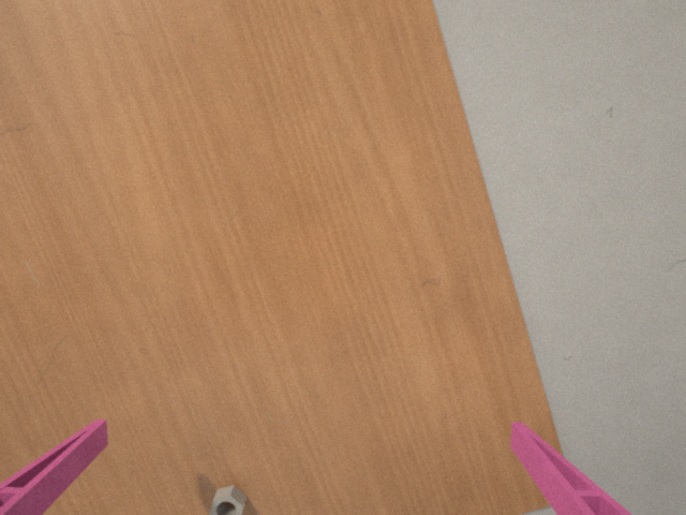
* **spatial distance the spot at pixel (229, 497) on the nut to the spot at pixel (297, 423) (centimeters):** 3.1
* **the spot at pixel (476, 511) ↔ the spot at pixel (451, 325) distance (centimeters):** 6.4
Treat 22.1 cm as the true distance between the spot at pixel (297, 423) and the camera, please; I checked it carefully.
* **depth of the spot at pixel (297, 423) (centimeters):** 22.1
